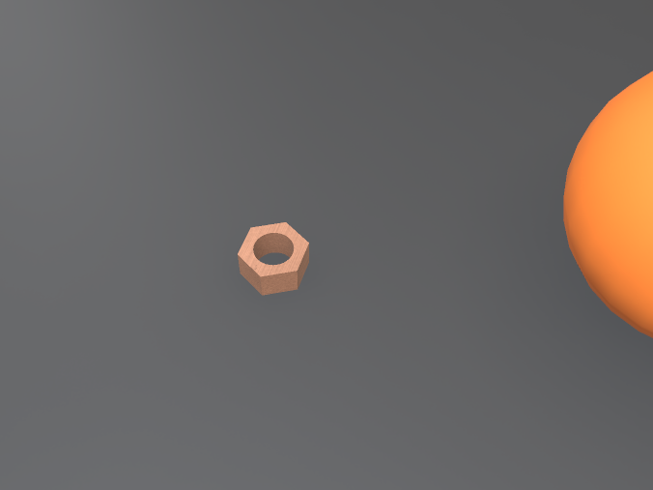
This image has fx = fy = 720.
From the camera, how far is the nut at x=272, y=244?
Roughly 22.9 centimetres.
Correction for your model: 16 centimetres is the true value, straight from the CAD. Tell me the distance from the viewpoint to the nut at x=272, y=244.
The camera is 16 centimetres from the nut at x=272, y=244.
